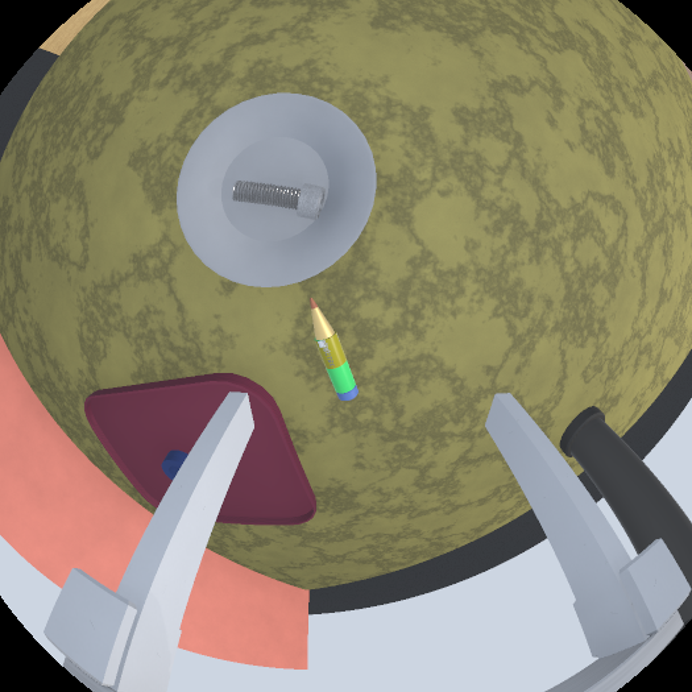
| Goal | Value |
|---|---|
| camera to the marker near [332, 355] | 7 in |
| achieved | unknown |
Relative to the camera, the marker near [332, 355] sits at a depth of 8 in.
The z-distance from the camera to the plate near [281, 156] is 6 in.
